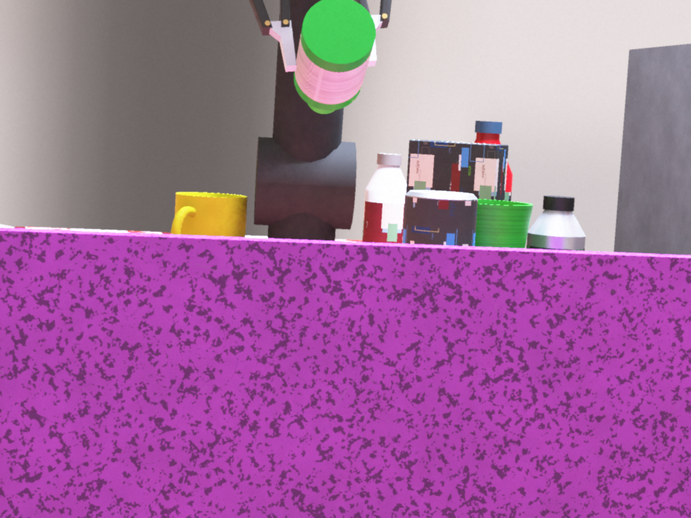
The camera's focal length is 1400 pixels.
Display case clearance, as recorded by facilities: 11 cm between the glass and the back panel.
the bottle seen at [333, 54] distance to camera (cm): 108.8
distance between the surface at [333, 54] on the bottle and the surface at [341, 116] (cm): 38.7
